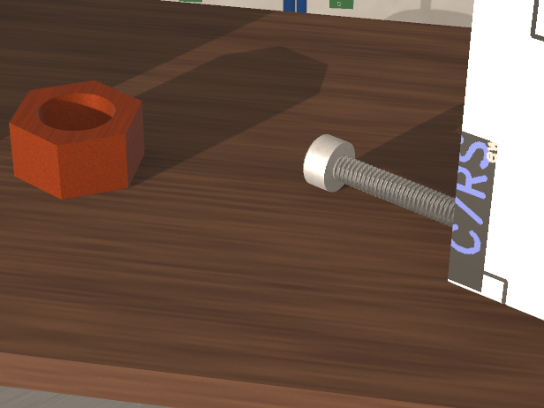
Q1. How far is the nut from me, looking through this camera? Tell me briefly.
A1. The depth of the nut is 0.325m.

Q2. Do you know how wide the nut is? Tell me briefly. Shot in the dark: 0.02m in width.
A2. The physical width of the nut comes out to 0.028m.

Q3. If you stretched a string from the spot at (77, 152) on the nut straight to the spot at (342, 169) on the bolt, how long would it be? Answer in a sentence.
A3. The vector from the spot at (77, 152) on the nut to the spot at (342, 169) on the bolt has a length of 0.056m.

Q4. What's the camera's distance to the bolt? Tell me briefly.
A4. The camera sees the bolt at a depth of 0.329m.

